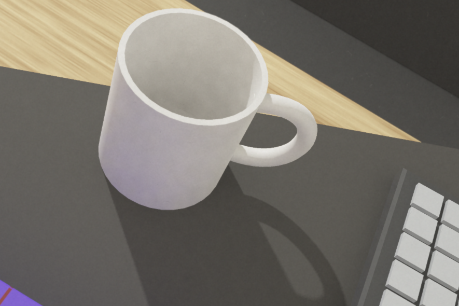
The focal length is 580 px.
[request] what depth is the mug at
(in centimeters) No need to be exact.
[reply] 33 centimeters
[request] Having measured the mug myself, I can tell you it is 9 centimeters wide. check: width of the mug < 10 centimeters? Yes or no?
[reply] Yes
